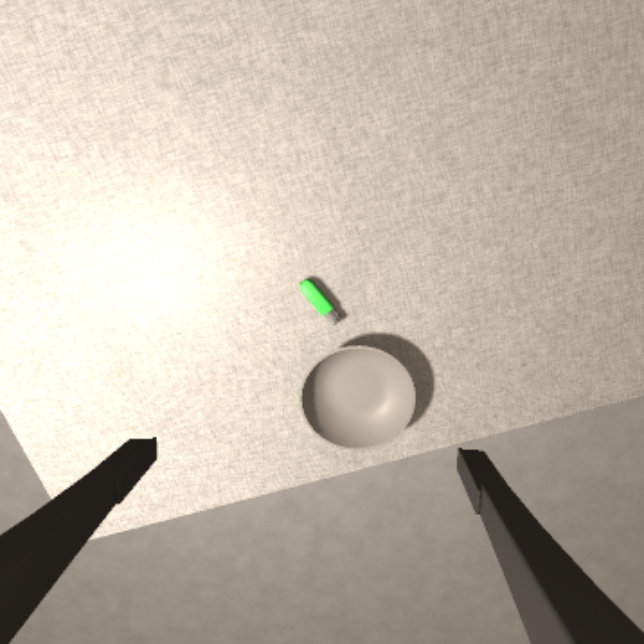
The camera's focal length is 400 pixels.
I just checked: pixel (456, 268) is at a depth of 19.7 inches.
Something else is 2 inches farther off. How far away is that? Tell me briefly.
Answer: Going by the figure you gave, it's 21.7 inches.
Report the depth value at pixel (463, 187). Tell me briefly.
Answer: 18.2 inches from the camera.
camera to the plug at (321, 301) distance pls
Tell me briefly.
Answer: It's 20.3 inches away.
